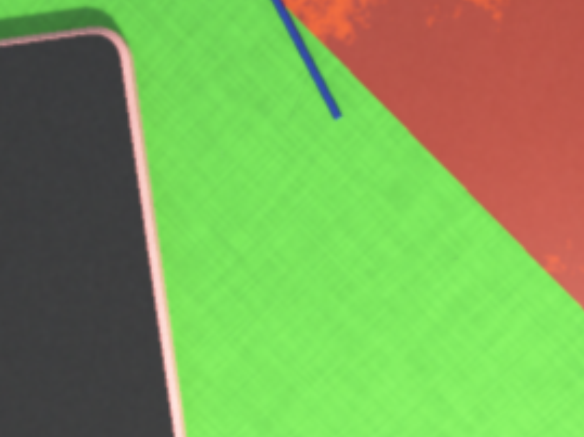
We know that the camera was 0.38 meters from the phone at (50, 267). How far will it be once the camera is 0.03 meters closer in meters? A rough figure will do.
That would be 0.35 meters.
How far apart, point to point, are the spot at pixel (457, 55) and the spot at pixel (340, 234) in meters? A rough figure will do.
0.08 meters
